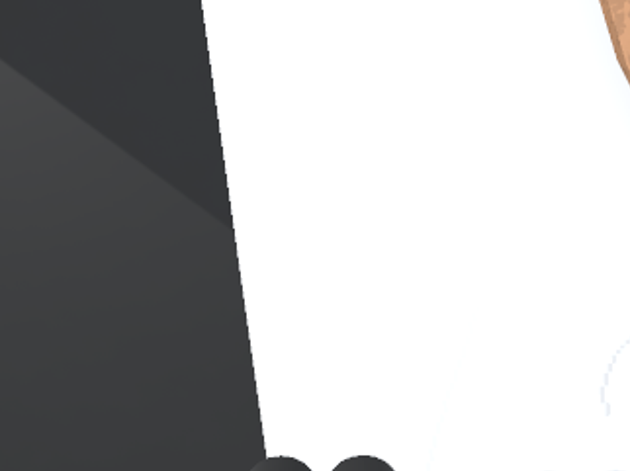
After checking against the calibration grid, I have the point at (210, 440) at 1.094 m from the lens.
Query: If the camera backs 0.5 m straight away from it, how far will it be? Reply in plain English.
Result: It works out to 1.594 m.
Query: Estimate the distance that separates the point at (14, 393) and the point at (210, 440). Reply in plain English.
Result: 0.187 m
